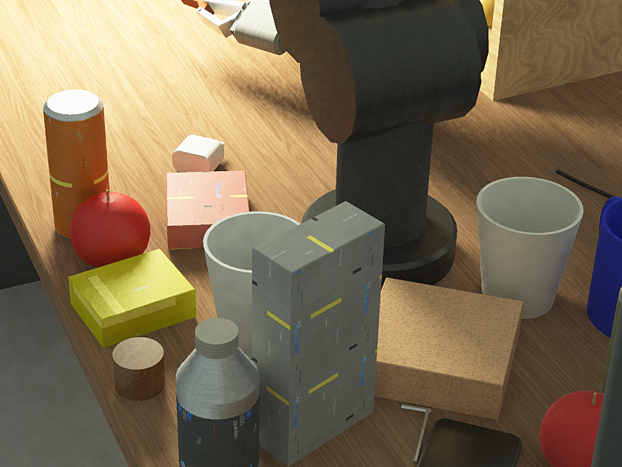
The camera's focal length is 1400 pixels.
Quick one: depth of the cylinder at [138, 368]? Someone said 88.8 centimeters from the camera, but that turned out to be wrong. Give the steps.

True size ≈ 4.0 cm
Endpoints: (113, 370), (164, 367)
Apparent size = sqrt((164 - 113)^2 + (370 - 367)^2) = 51 px
Depth = focal length * true size / apparent size = 1400 * 4.0 / 51 = 109.8 cm
